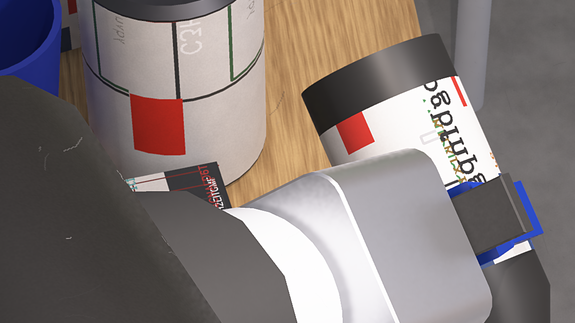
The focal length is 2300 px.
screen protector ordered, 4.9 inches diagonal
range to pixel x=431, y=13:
82.9 inches.
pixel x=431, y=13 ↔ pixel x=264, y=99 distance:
46.1 inches.
